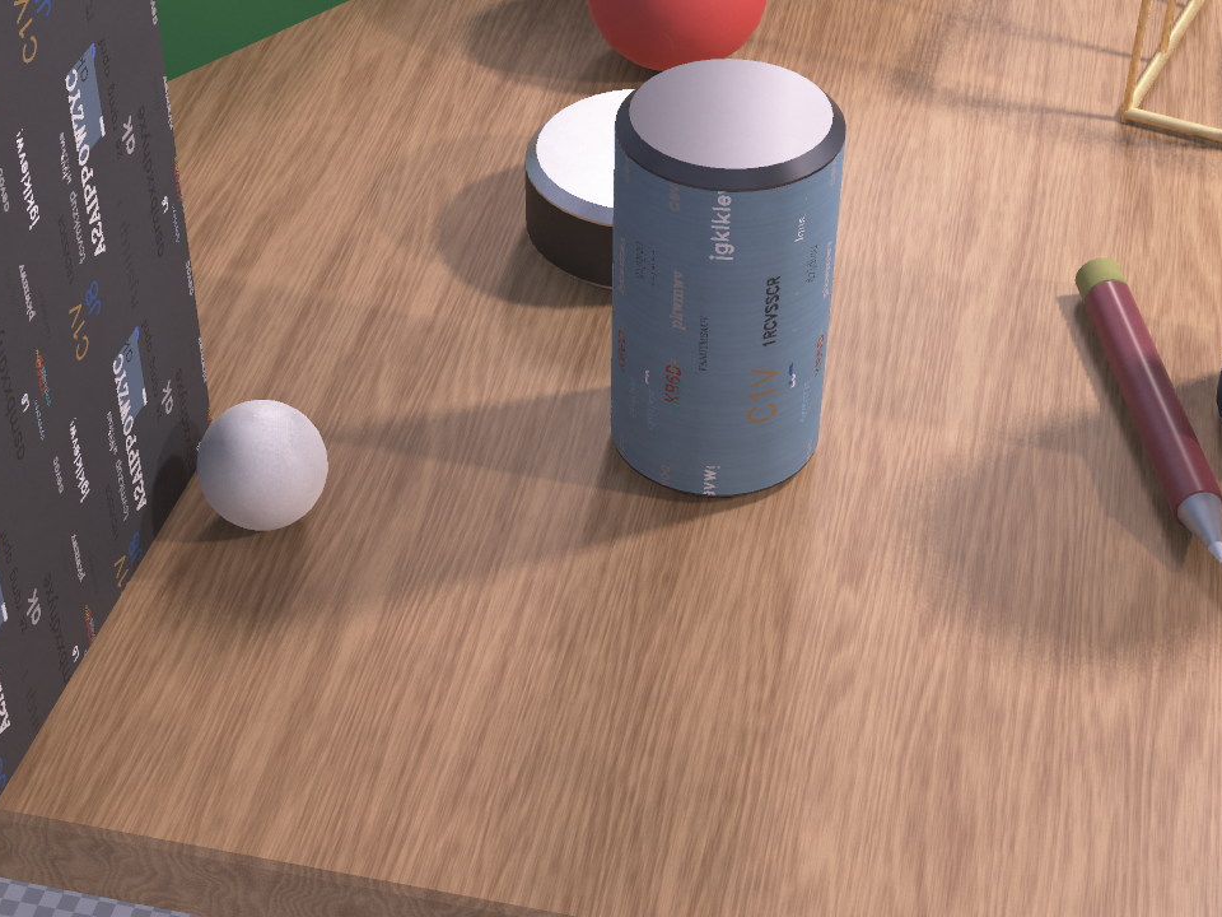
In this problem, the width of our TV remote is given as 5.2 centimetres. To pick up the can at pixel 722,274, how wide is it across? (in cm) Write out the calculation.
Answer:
Distance from the camera ≈ 68.1 cm
Edges: (612, 272), (831, 283)
Apparent size = √((831 - 612)² + (283 - 272)²) = 219 px
Focal length ≈ 2320 px
Actual size = distance from the camera · apparent size / focal length = 68.1 · 219 / 2320 = 6.4 cm
